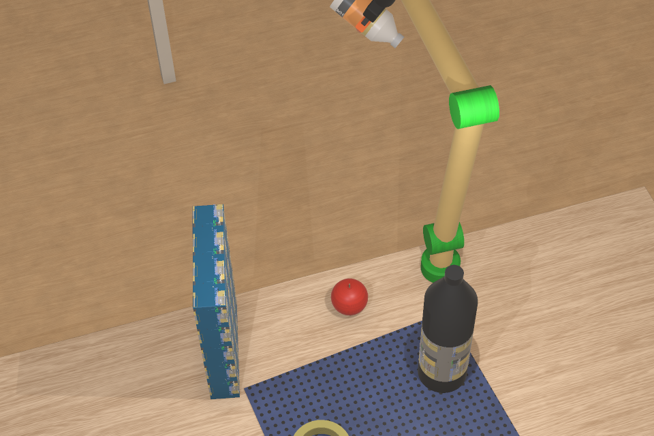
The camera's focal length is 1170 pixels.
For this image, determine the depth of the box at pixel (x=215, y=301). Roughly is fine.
That's 1.8 meters.

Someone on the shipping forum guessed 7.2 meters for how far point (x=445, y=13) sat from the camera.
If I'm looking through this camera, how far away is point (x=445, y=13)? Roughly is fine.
Depth: 3.9 meters.

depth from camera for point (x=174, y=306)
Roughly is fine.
Estimated at 3.2 meters.

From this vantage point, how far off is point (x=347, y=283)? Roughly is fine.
Roughly 2.2 meters from the viewpoint.

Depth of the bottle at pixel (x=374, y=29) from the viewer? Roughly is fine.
2.4 meters, roughly.

